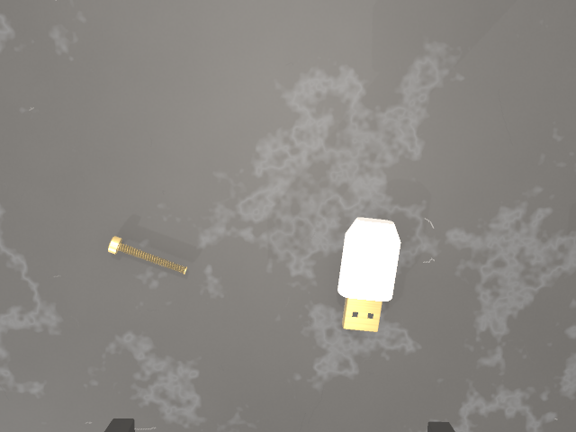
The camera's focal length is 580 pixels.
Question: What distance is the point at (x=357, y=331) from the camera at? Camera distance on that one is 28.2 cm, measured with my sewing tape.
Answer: 28.2 cm

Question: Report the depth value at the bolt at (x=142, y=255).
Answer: 26.6 cm

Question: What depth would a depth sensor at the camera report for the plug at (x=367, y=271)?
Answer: 26.2 cm

